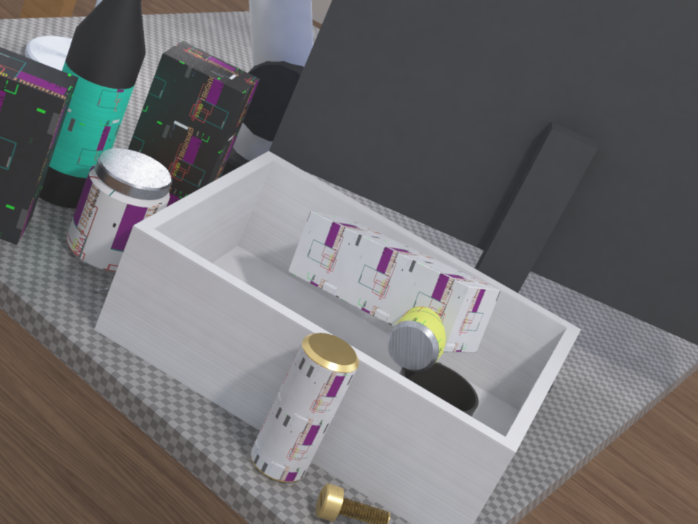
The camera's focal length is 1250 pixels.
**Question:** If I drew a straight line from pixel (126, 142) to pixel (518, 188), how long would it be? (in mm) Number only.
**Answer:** 502

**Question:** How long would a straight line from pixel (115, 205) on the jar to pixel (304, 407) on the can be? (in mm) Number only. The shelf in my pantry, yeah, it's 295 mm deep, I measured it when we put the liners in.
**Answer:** 319

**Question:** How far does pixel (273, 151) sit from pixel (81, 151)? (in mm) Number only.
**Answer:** 223

